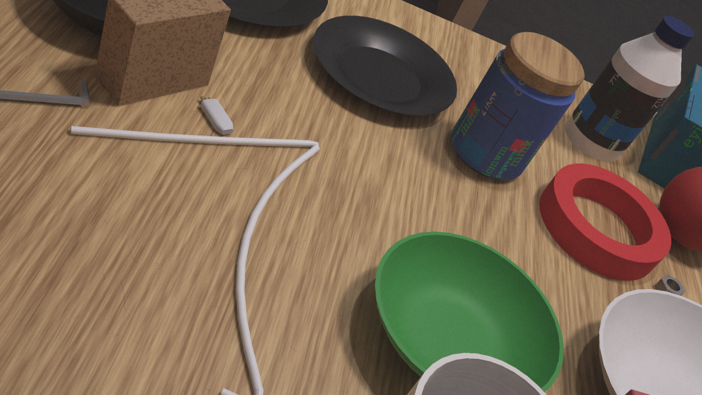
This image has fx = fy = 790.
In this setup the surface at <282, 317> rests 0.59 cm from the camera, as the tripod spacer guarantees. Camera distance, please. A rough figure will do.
Roughly 49 cm. The 0.59 cm figure must have the wrong number or unit.
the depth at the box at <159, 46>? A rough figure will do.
55 cm from the camera.
